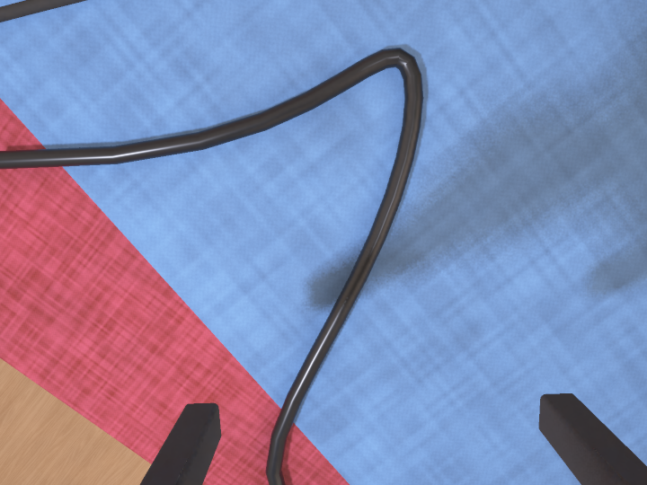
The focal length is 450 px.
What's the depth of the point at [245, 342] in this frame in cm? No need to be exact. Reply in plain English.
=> Measured from the camera, the point at [245, 342] is 18 centimeters away.
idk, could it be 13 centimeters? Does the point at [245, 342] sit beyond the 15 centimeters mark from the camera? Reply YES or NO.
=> YES
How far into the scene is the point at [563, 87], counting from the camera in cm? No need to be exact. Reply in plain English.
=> The camera is separated from the point at [563, 87] by 16 centimeters.
